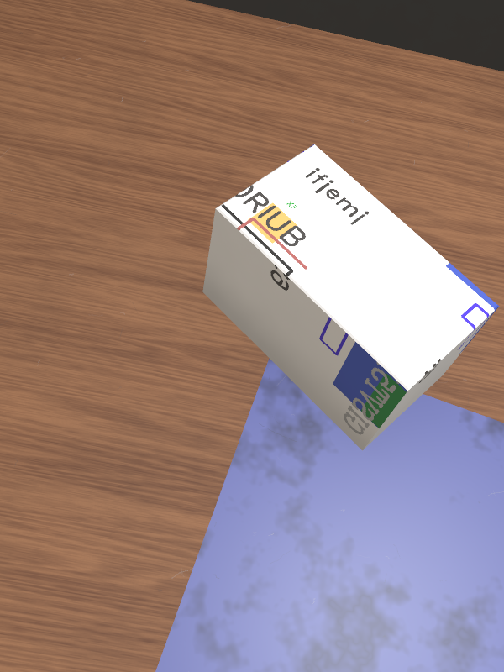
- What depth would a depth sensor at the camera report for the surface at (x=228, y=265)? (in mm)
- 374 mm
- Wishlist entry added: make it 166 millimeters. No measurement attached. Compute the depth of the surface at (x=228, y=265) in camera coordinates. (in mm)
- 374 mm
